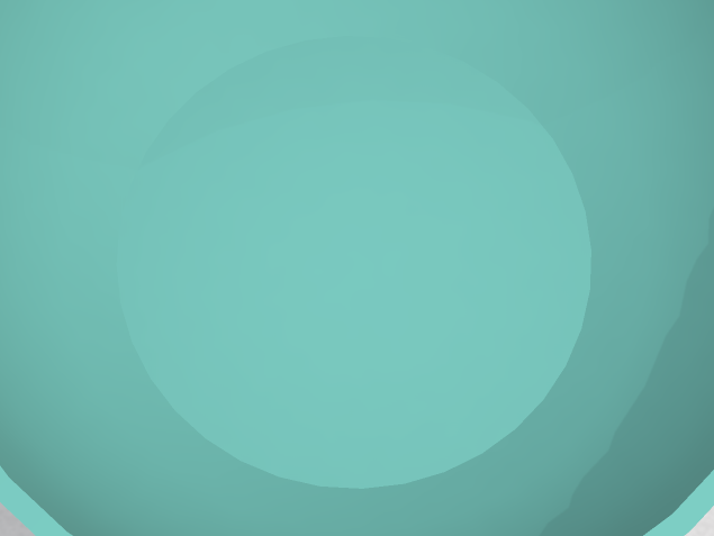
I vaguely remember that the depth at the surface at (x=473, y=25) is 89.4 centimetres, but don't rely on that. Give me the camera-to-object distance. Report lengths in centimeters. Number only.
46.7

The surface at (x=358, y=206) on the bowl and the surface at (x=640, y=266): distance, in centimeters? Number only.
3.9

